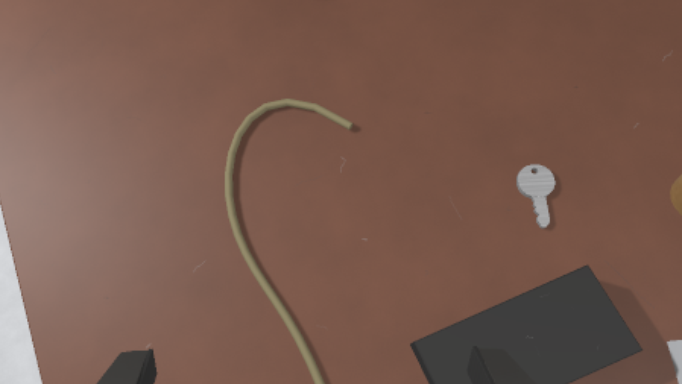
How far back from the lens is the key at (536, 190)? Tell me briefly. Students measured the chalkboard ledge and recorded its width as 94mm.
Depth: 303mm.
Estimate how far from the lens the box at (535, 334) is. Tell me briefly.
Around 257mm.
